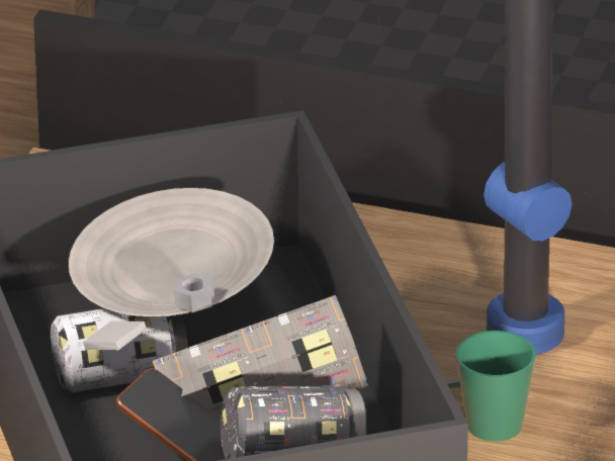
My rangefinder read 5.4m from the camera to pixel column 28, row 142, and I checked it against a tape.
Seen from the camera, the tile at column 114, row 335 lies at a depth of 4.26m.
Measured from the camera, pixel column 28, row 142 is 5.4m away.
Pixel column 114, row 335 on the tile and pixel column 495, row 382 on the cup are 0.31m apart.
